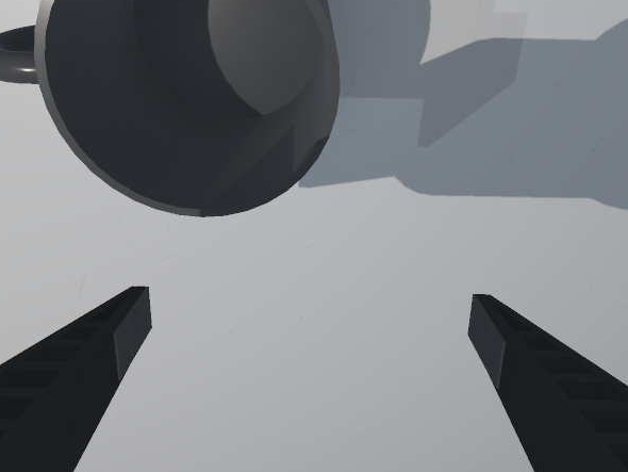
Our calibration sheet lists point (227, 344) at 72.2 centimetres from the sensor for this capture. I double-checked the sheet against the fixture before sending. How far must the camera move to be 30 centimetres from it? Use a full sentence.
Going by the figure you gave, it's 42.2 centimetres.
